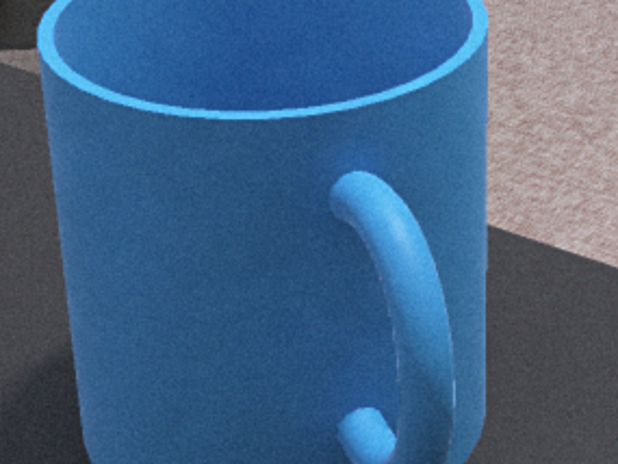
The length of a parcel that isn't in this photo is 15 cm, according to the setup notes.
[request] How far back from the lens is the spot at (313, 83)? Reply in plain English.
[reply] Close to 43.1 cm.
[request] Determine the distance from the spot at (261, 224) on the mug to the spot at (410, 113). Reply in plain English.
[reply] Approximately 3.4 cm.
